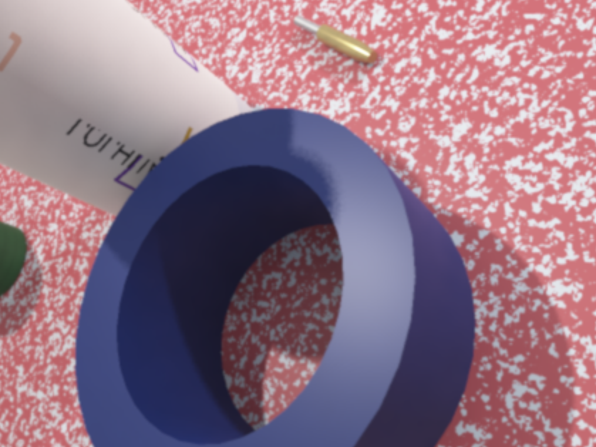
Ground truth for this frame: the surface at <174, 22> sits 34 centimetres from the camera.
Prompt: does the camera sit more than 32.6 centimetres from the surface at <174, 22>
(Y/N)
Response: Y.

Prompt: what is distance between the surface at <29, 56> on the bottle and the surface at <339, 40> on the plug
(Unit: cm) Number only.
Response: 12.6

